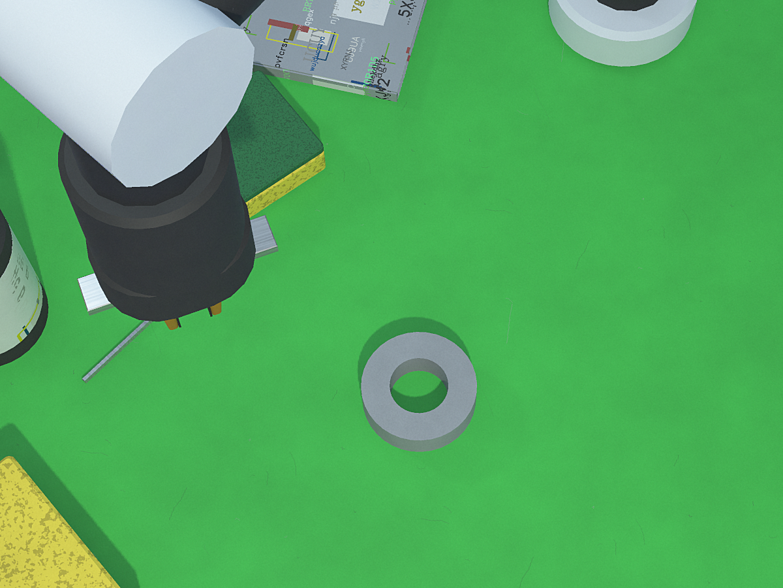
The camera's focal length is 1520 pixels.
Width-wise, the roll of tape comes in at 6.2 cm.
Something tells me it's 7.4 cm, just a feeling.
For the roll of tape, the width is 6.2 cm.
